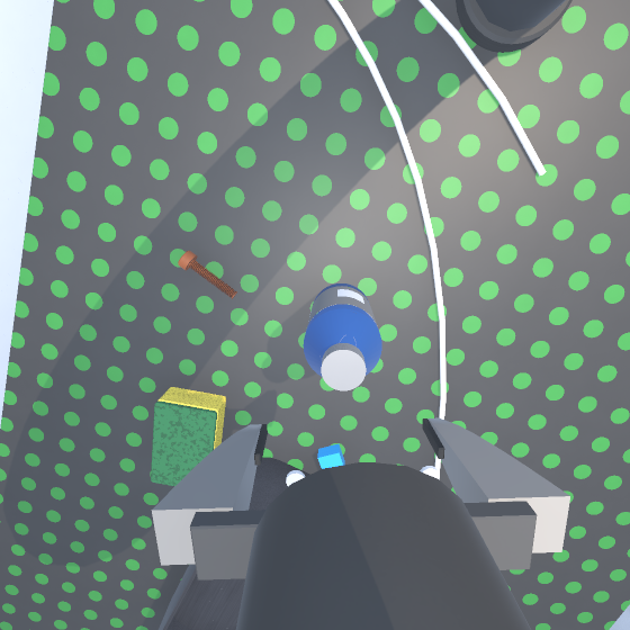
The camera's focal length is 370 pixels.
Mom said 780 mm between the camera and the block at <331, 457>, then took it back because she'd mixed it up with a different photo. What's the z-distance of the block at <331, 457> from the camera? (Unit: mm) roughly 421 mm
